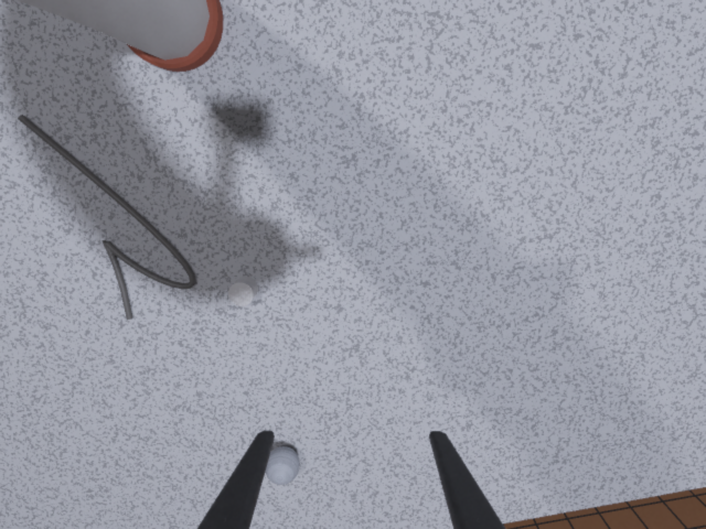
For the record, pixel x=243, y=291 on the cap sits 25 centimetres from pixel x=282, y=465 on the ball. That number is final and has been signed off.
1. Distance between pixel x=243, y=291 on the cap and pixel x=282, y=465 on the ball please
Straight line: 25 centimetres.
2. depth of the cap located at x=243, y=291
The camera is 52 centimetres from the cap located at x=243, y=291.
